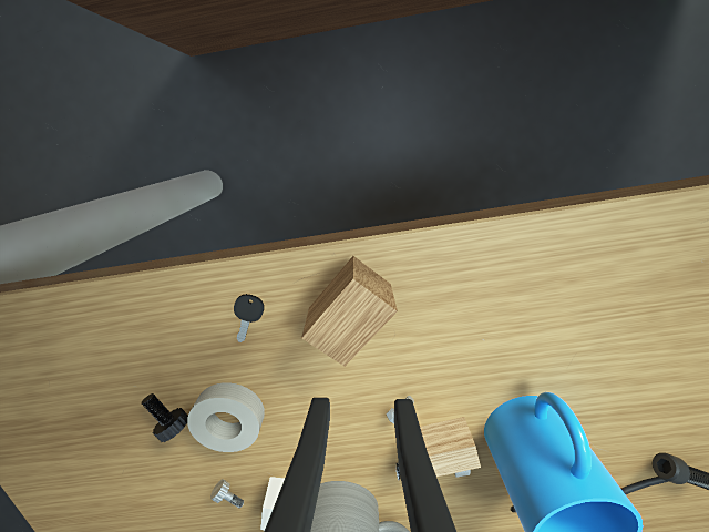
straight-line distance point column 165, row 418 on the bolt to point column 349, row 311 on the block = 206 mm
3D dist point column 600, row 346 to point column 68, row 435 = 504 mm
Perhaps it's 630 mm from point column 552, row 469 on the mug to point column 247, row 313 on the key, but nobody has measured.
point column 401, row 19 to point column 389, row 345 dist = 1015 mm
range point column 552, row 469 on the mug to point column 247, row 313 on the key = 261 mm
